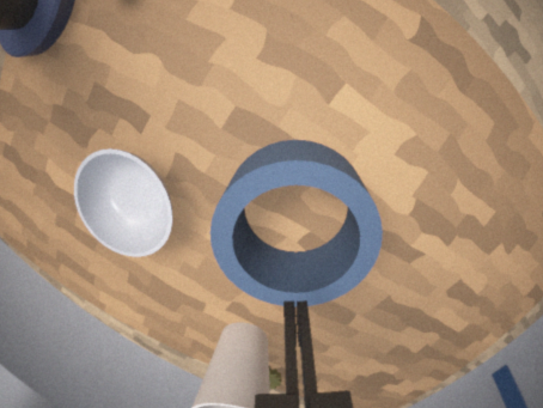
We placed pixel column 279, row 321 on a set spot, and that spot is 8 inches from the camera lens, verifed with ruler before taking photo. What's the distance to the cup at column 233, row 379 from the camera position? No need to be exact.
The depth is 6 inches.
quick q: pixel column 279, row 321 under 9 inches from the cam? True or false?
true
